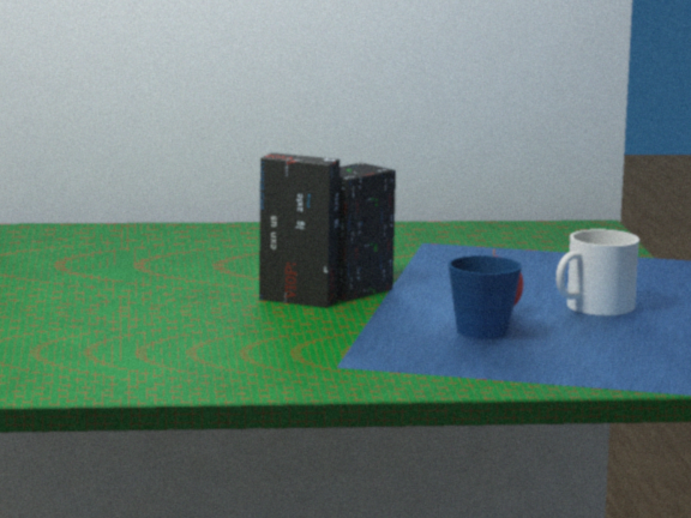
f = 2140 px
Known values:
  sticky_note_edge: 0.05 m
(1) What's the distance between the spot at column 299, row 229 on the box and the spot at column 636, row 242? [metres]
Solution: 0.43 m
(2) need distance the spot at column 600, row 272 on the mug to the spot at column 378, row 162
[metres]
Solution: 0.59 m
